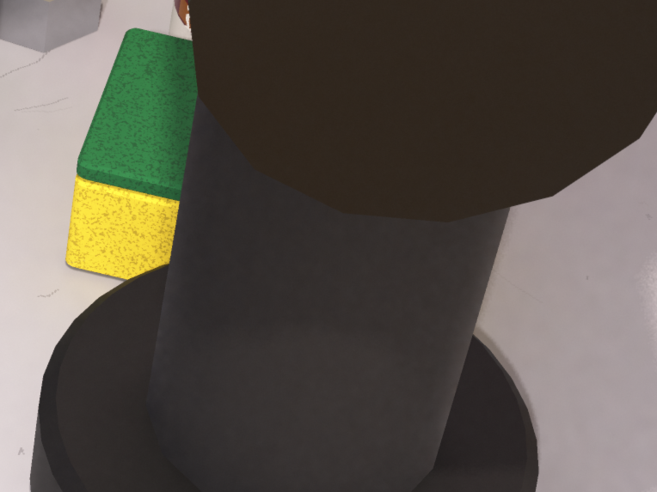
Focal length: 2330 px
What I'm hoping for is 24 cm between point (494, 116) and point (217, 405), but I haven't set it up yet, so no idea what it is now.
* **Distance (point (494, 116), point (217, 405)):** 12.3 cm.
